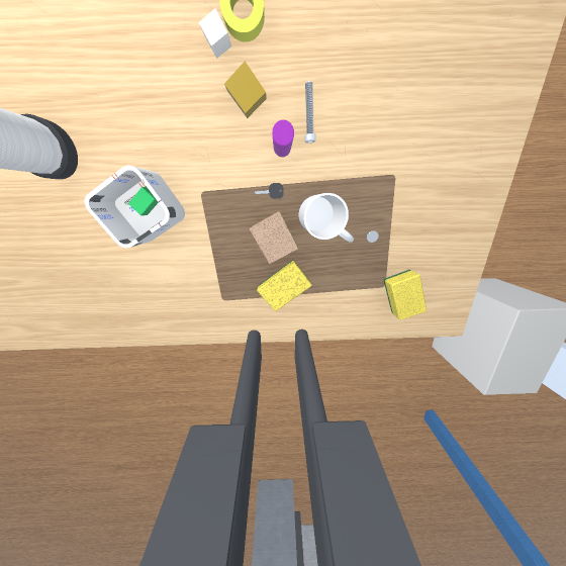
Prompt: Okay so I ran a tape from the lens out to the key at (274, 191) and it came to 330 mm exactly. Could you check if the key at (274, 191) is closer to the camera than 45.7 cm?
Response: Yes.

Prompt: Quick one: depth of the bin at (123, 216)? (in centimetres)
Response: 34

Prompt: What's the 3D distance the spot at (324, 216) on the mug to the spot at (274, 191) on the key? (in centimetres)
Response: 9

